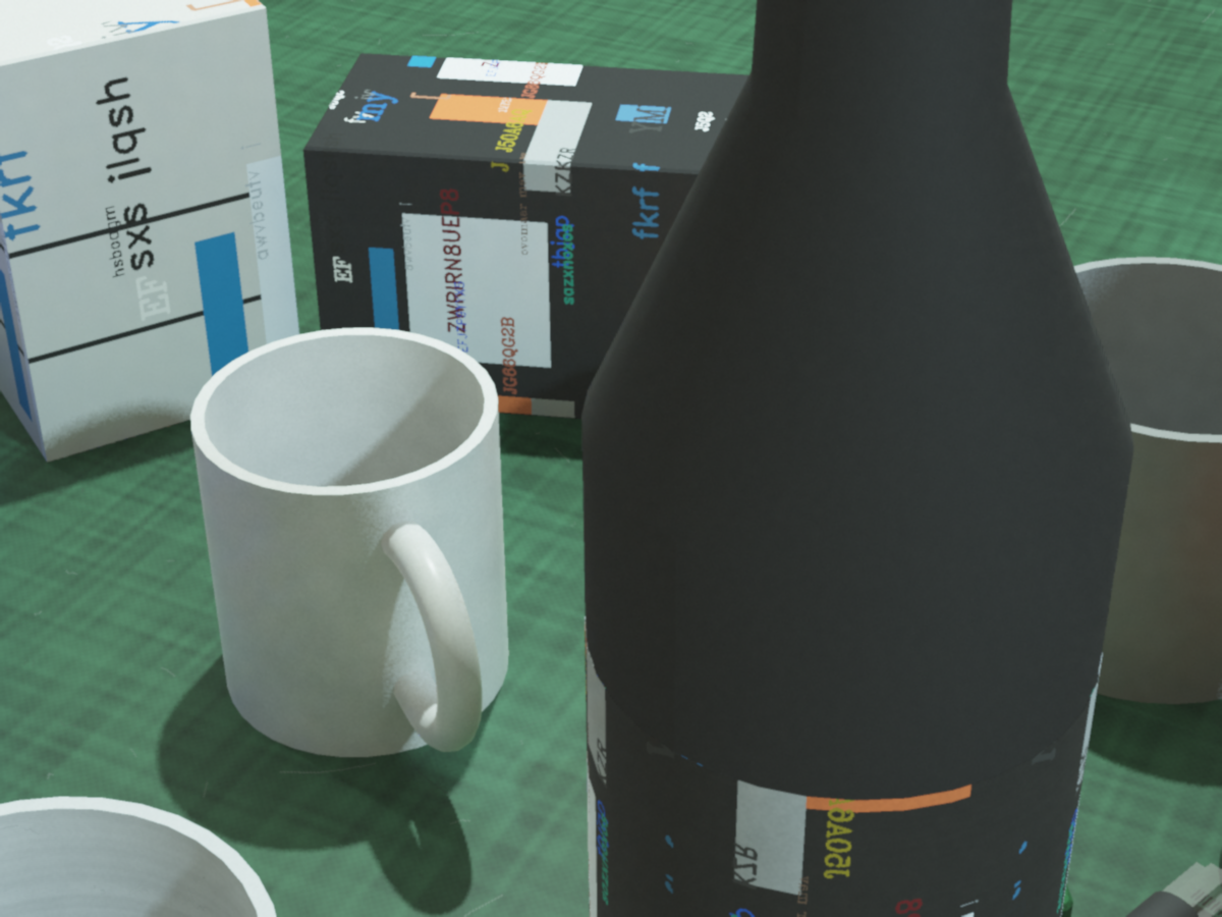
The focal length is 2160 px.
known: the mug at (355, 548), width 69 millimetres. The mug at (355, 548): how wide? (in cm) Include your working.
Physical span ~ 6.9 cm (your figure)
Answer: 6.9 cm
